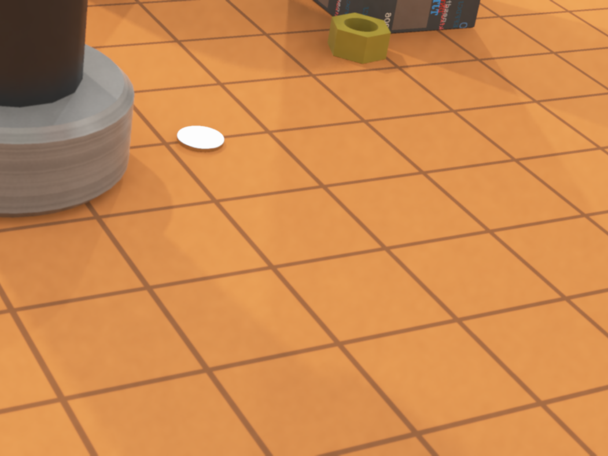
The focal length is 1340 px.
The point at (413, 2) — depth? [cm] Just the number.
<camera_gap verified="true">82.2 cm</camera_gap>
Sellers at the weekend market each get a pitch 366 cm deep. 82.2
